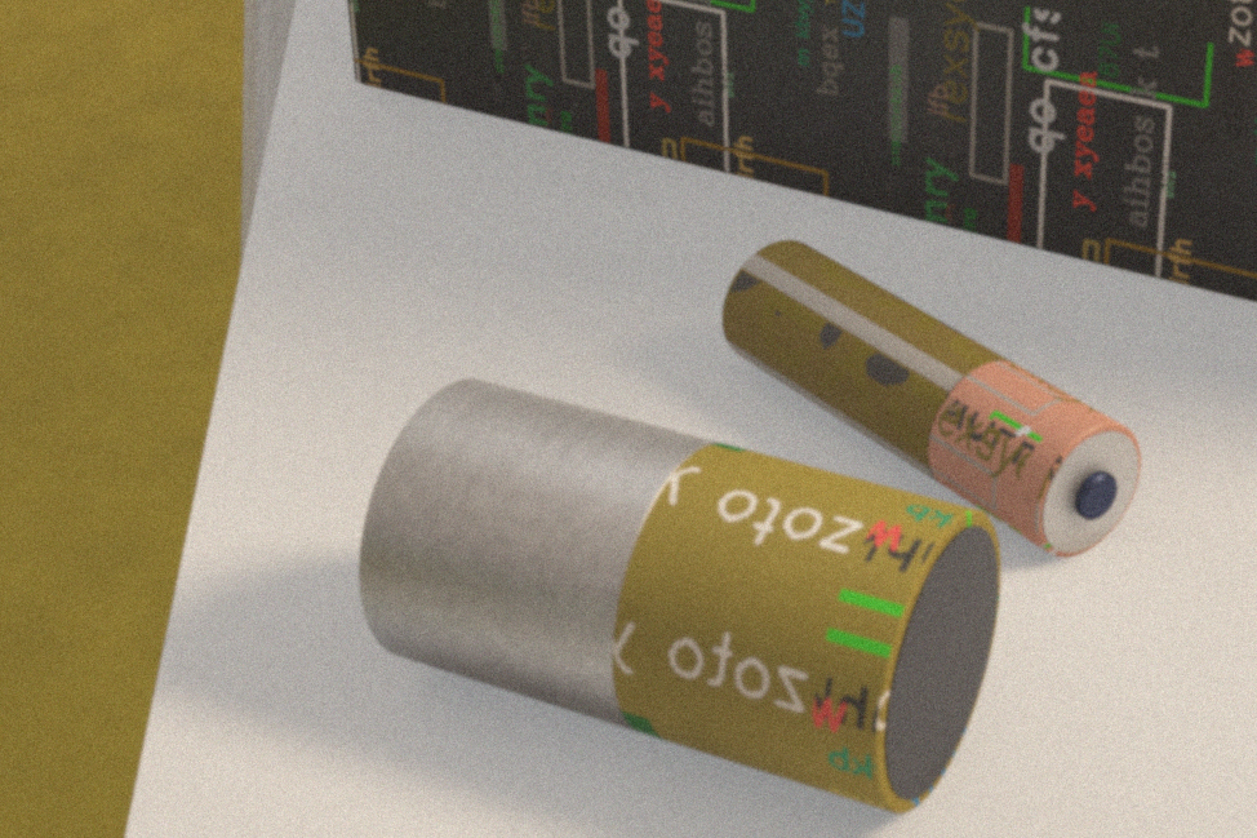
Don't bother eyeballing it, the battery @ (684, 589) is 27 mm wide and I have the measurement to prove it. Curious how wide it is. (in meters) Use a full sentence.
The span of the battery @ (684, 589) from edge to edge is 0.027 metres.
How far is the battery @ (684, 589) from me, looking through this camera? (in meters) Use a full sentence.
Relative to the camera, the battery @ (684, 589) sits at a depth of 0.218 metres.
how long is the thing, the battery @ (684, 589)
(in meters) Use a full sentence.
The true length of the battery @ (684, 589), not its pixel size, is 0.059 metres.
